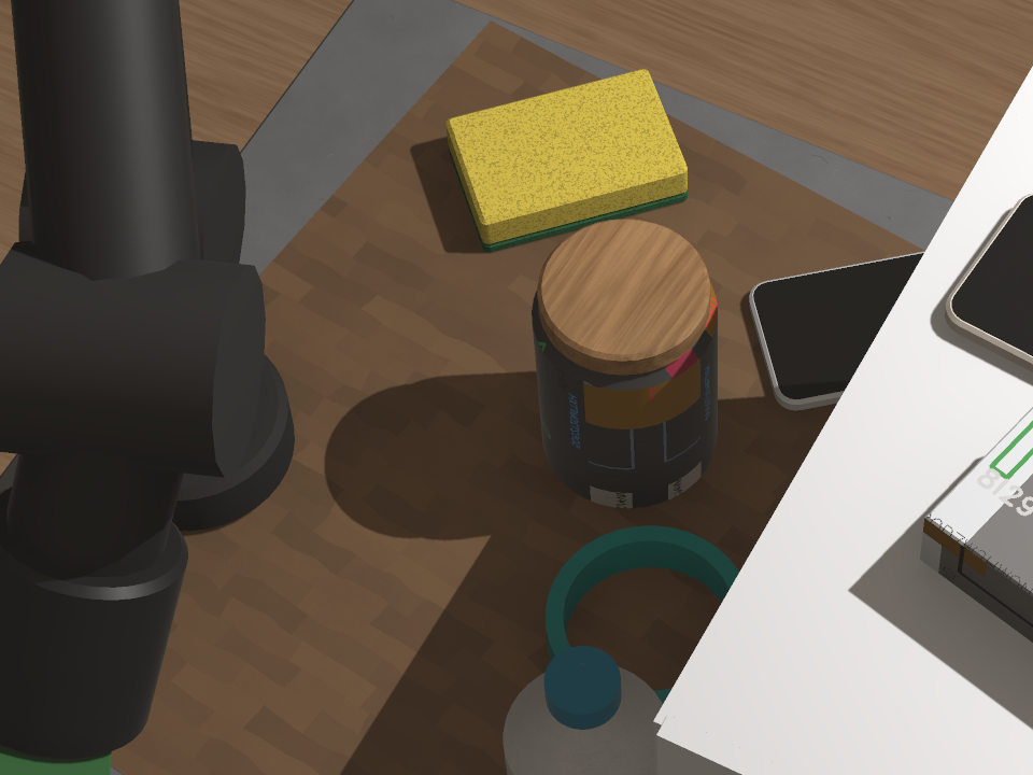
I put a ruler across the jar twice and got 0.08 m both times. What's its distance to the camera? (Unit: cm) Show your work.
Actual span ≈ 8.0 cm (given)
Edge pixels: (536, 363), (717, 363)
Span in the image = 717 - 536 = 181 px
Focal length ≈ 3100 px
Distance = focal length · actual span / span in the image = 3100 · 8.0 / 181 = 137.0 cm
